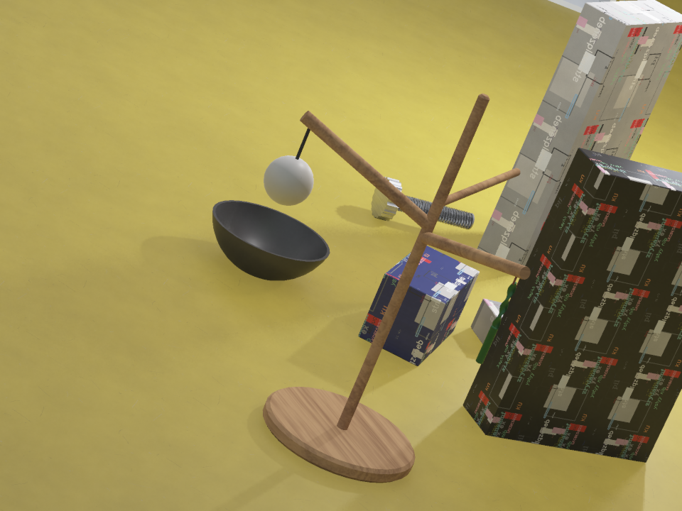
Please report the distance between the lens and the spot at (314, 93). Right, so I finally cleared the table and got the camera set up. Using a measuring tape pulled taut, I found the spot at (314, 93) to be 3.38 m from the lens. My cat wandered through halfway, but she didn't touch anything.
3.38 m
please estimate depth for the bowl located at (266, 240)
2.74 m
